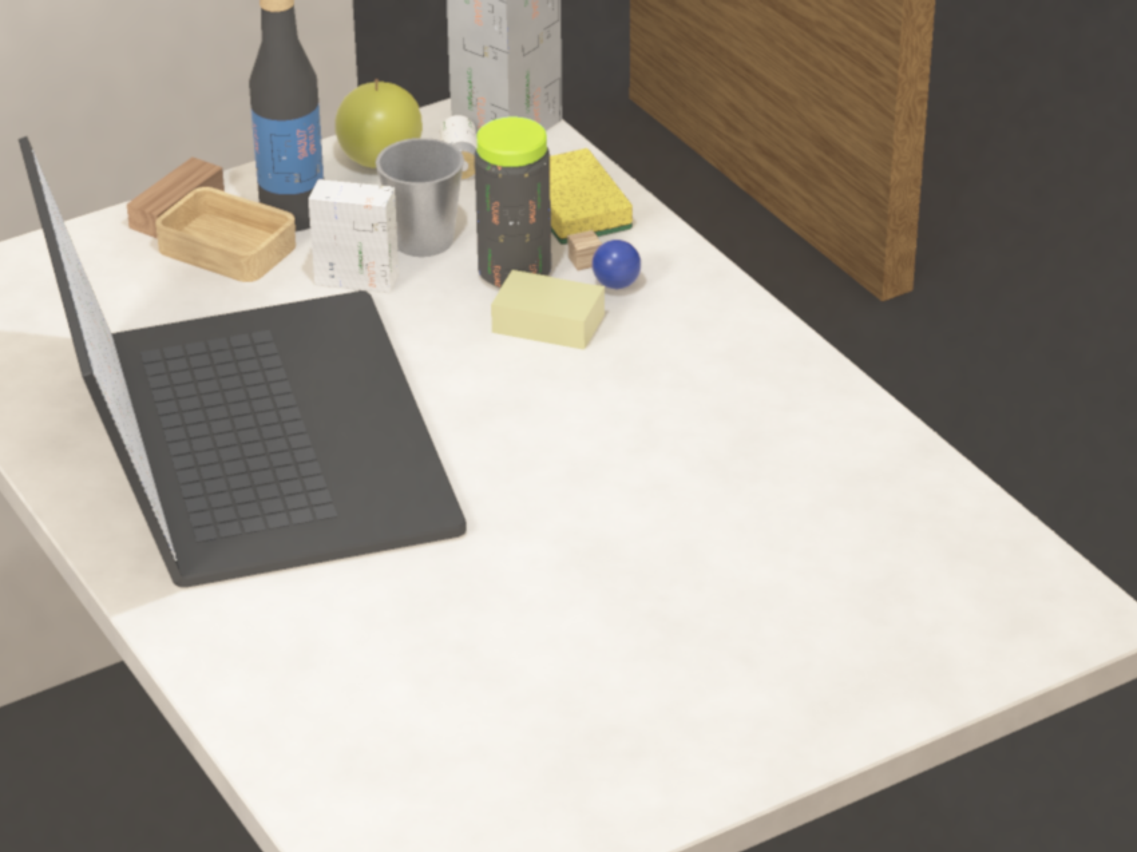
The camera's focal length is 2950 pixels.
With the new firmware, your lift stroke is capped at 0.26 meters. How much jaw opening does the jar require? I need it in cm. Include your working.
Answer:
Depth ~ 248.9 cm
Endpoints: (476, 204), (550, 201)
Apparent size = sqrt((550 - 476)**2 + (204 - 201)**2) = 74 px
True size = depth * apparent size / focal length = 248.9 * 74 / 2950 = 6.2 cm
